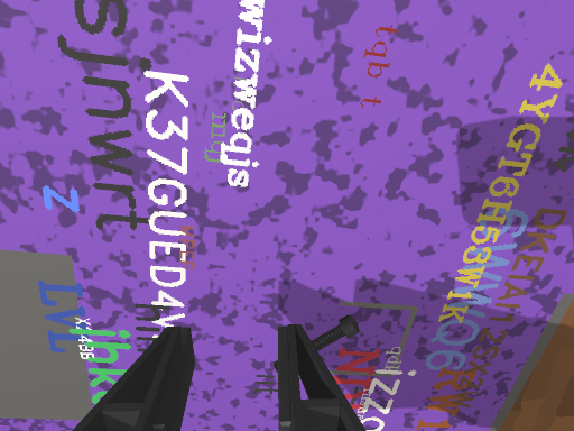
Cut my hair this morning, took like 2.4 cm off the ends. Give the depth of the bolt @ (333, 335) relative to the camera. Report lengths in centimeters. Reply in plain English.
The bolt @ (333, 335) sits 14.9 cm from the camera.
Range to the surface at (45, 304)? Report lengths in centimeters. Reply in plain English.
The camera sees the surface at (45, 304) at a depth of 14.2 cm.
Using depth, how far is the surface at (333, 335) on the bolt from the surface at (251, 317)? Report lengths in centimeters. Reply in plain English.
Between the surface at (333, 335) on the bolt and the surface at (251, 317), the distance is 3.2 cm.
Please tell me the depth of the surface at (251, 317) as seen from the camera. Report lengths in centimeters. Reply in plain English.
The distance from the camera to the surface at (251, 317) is 15 cm.
